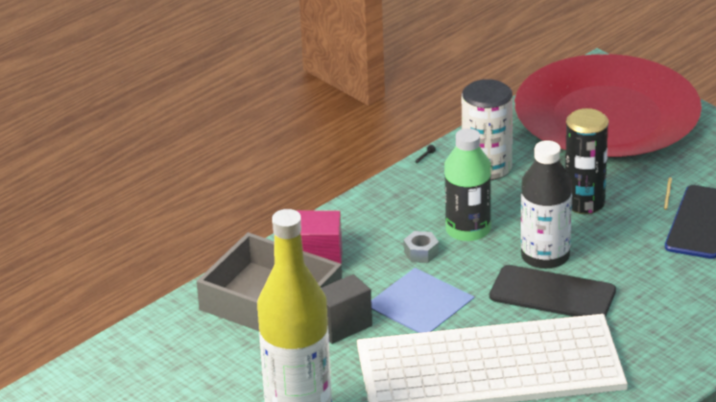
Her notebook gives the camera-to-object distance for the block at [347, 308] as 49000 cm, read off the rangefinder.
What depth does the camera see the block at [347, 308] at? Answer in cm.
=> About 271 cm, going by the photo. Is 49000 cm a typo?
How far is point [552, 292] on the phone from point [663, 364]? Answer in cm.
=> Close to 18 cm.
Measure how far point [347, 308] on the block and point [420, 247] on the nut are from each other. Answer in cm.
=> Close to 18 cm.
